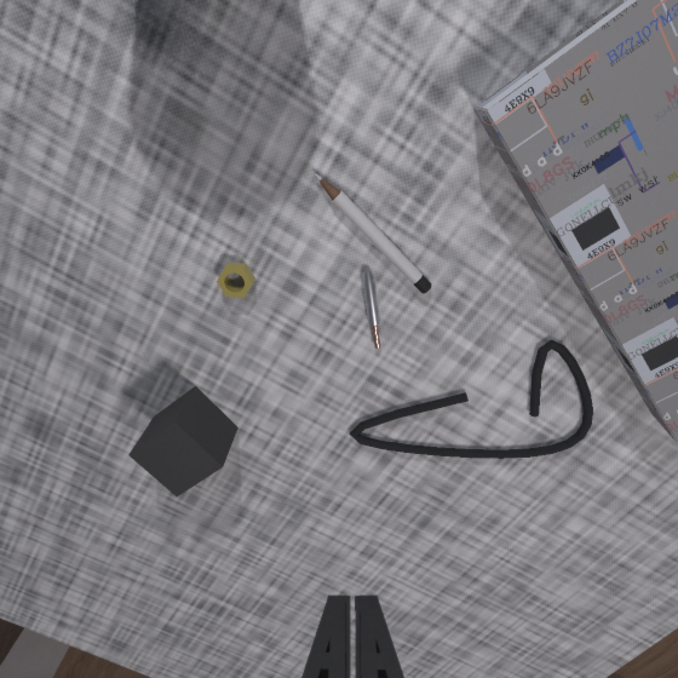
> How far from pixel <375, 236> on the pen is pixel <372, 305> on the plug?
roughly 1.7 inches
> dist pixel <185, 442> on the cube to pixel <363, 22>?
roughly 10.3 inches
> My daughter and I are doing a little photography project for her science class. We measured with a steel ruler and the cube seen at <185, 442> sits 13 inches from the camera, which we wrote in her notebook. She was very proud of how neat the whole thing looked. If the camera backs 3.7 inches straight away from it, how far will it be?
16.7 inches
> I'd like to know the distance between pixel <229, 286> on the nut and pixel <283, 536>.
roughly 8.6 inches
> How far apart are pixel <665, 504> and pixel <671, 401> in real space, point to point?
roughly 4.8 inches
